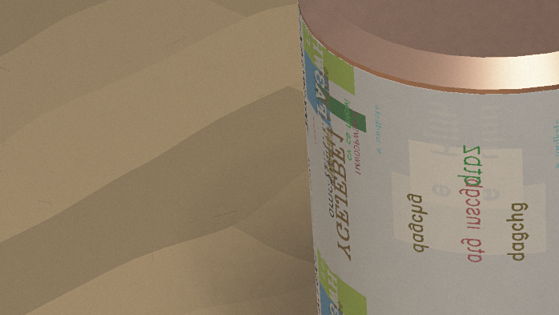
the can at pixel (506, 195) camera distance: 53.5 centimetres
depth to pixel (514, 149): 52.9 centimetres
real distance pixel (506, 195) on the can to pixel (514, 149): 1 centimetre
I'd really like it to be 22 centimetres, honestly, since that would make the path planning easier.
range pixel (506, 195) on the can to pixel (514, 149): 1 centimetre
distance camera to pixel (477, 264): 54.3 centimetres
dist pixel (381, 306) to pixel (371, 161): 3.2 centimetres
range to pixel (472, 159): 53.1 centimetres
